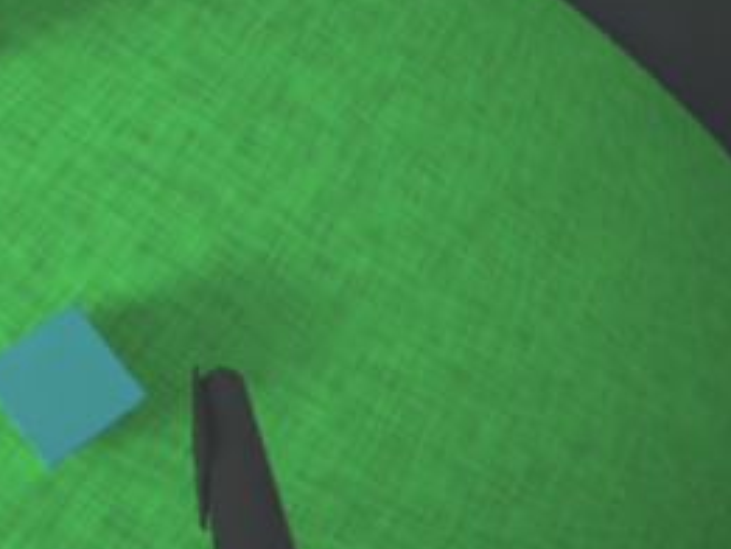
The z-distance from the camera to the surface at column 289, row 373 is 288mm.
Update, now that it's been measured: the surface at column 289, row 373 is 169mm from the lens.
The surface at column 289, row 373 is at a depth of 169mm.
